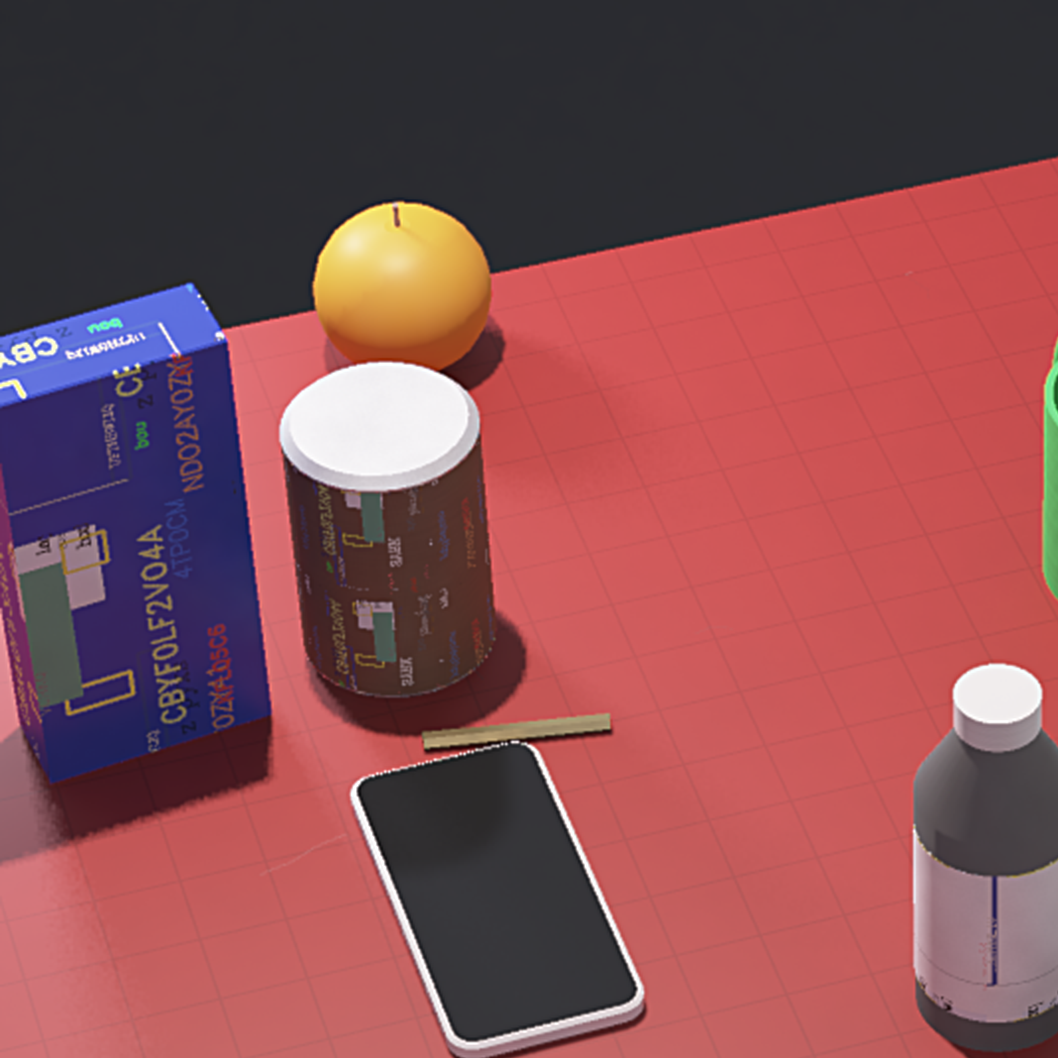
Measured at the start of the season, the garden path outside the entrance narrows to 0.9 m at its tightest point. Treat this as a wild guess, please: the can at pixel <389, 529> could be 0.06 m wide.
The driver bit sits 2.05 m from the camera.
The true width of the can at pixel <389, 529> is 0.07 m.
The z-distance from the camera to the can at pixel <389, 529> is 2.01 m.
